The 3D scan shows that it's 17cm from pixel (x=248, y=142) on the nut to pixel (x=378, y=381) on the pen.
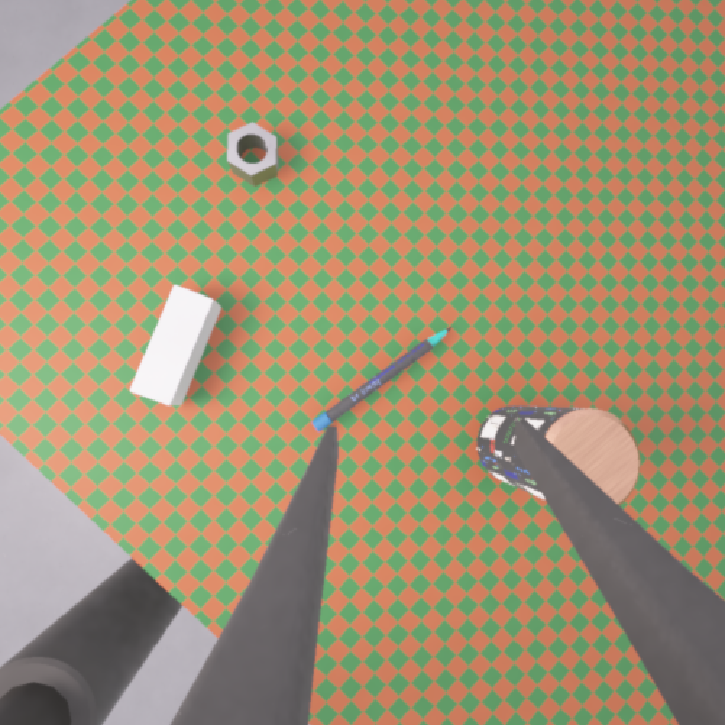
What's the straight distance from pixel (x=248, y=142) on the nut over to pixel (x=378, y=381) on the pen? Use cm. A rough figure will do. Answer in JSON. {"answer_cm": 17}
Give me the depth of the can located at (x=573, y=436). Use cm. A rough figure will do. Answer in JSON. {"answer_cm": 20}
